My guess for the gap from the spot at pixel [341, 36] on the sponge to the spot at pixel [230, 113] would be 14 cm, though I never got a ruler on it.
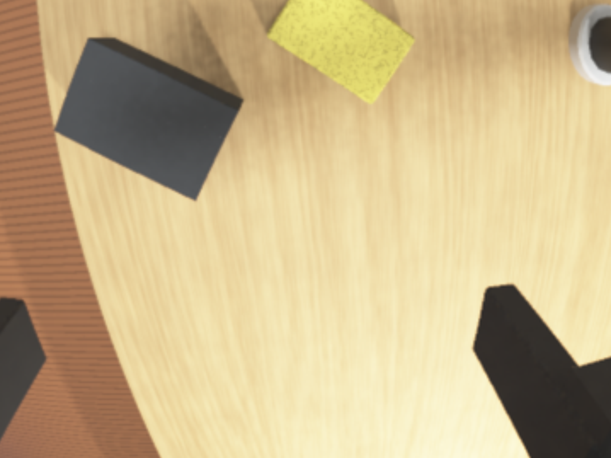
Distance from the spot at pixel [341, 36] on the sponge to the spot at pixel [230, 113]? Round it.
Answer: Close to 11 cm.
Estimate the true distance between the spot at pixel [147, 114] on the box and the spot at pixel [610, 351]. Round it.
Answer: My estimate is 72 cm.
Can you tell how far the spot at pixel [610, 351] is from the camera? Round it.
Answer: I'd estimate 58 cm.
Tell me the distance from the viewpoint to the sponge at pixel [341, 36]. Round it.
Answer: It's about 35 cm away.
